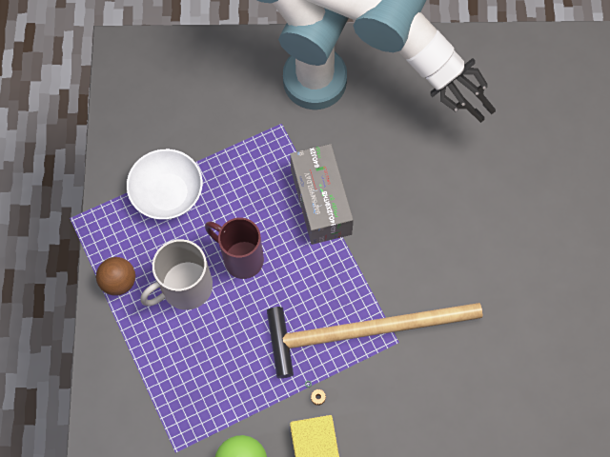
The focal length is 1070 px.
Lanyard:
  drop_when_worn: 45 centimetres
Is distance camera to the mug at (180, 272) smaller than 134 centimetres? No
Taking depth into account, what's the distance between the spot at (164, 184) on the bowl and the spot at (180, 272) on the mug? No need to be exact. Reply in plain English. The direct distance between the spot at (164, 184) on the bowl and the spot at (180, 272) on the mug works out to 16 centimetres.
